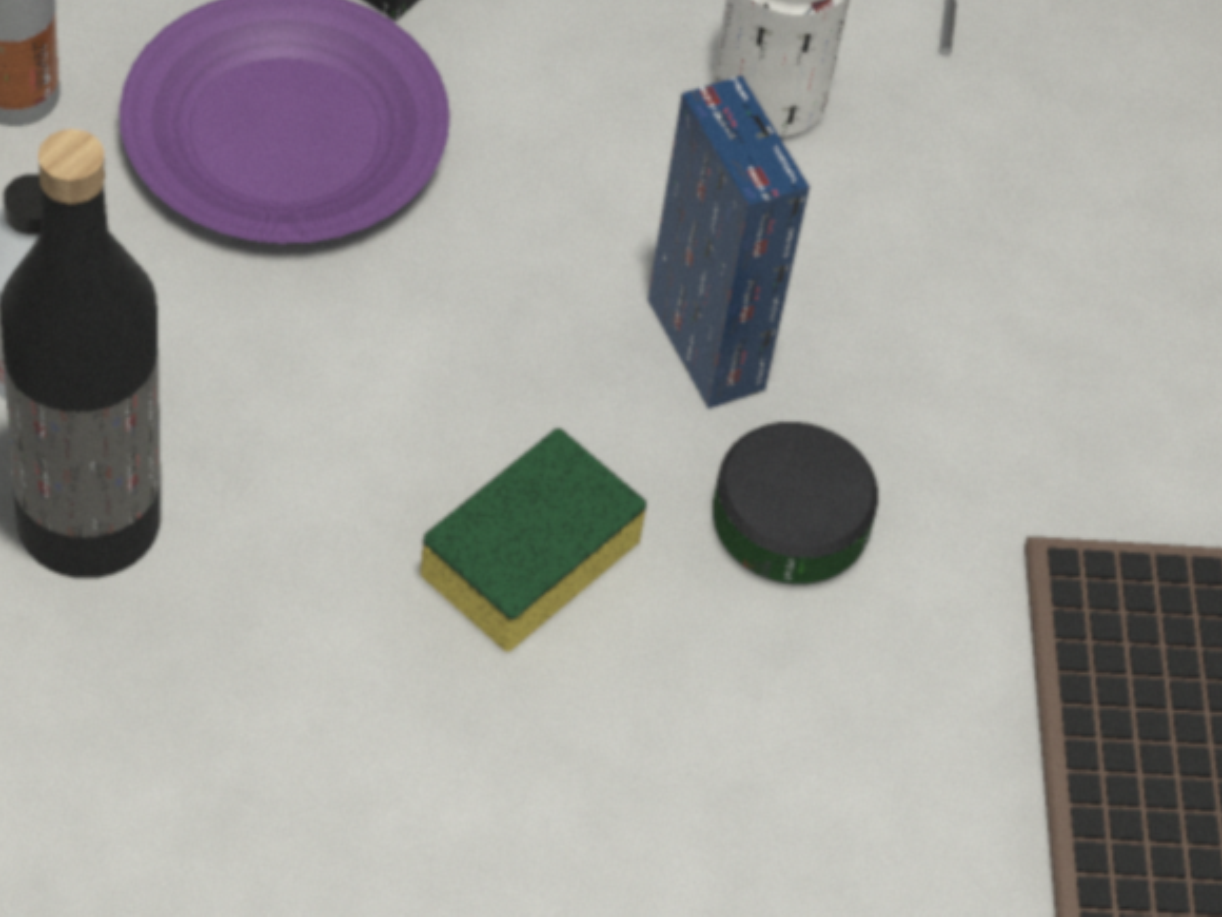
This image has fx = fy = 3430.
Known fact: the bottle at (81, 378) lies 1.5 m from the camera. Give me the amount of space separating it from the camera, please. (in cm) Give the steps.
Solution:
Depth ≈ 150.0 cm, as given
There's nothing to calculate: the depth is 150.0 cm.
